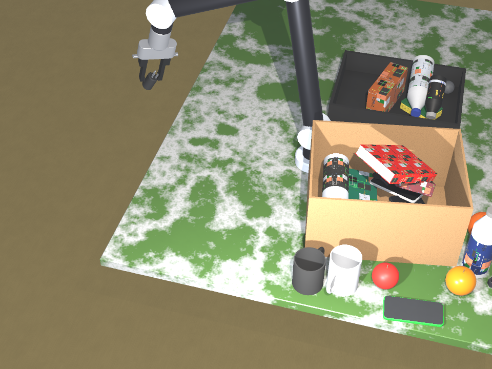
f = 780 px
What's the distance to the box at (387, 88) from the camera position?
roughly 2.44 metres
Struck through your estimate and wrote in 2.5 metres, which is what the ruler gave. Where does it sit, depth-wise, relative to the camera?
2.5 metres
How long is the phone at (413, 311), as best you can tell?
roughly 0.15 metres
